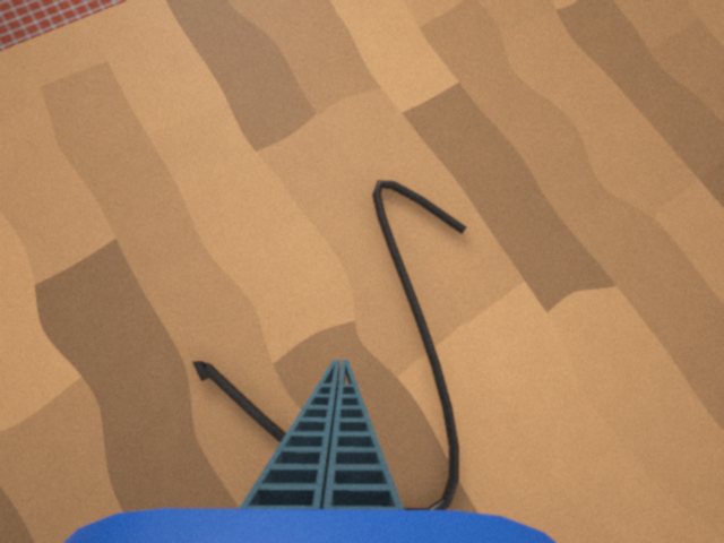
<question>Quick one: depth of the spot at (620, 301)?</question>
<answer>21.6 centimeters.</answer>
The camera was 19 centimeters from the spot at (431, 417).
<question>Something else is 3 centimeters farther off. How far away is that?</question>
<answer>22 centimeters.</answer>
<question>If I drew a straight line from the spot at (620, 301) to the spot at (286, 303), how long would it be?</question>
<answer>18.2 centimeters.</answer>
